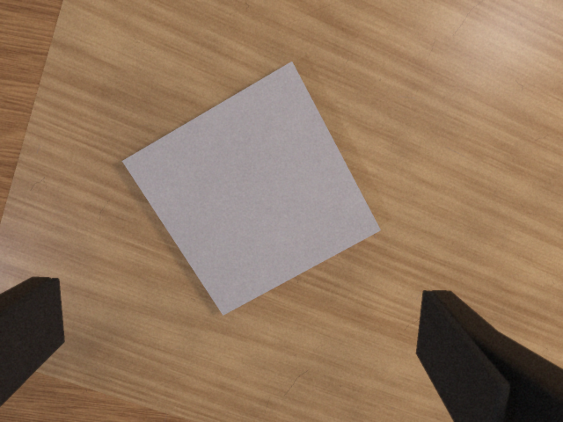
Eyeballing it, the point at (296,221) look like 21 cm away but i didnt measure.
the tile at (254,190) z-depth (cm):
23.3
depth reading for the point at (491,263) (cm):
25.7
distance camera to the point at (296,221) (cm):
23.8
